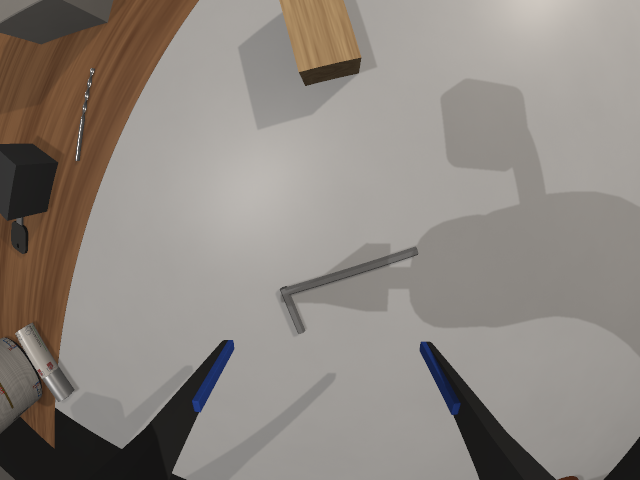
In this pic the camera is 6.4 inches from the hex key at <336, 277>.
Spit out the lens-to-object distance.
6.4 inches
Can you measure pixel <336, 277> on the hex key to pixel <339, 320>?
1.1 inches
